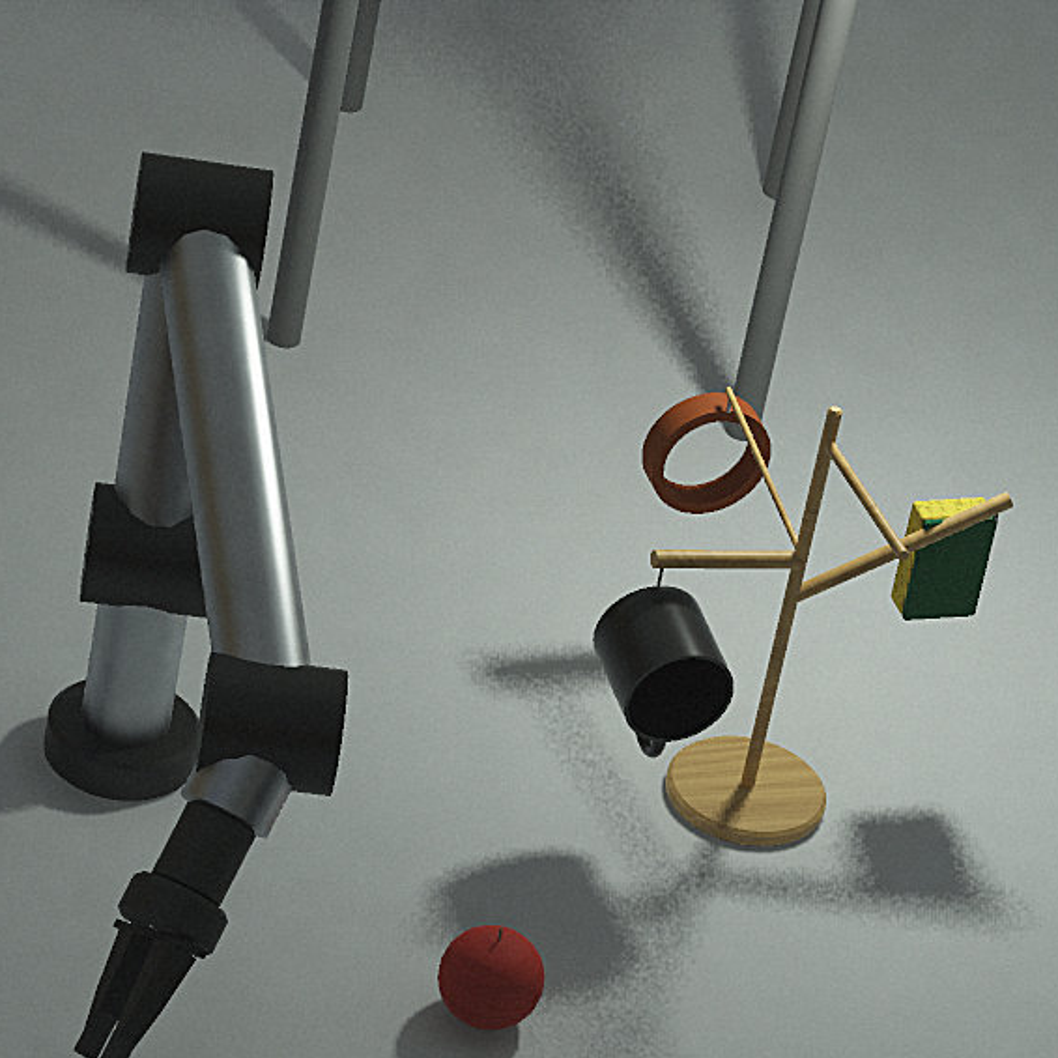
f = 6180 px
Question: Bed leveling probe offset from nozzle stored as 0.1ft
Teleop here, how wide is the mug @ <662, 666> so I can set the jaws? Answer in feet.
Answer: 0.3ft

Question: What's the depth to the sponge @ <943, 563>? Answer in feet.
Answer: 14.9ft

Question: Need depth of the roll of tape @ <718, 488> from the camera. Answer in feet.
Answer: 15.3ft

